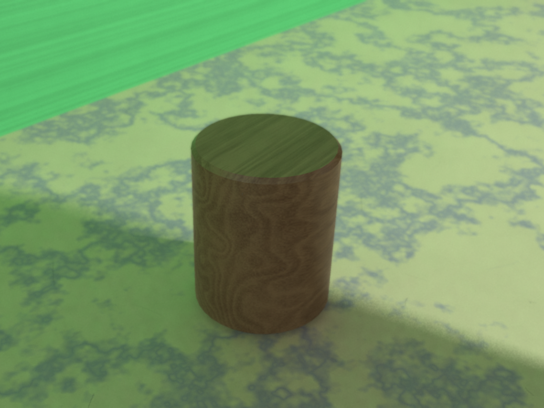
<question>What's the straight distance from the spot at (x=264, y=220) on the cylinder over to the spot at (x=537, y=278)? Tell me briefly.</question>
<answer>~12 centimeters</answer>
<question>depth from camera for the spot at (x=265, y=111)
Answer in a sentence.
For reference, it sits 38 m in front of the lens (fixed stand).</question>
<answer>I think there's been a mix-up: it looks like 38.4 centimeters, not 38 m.</answer>
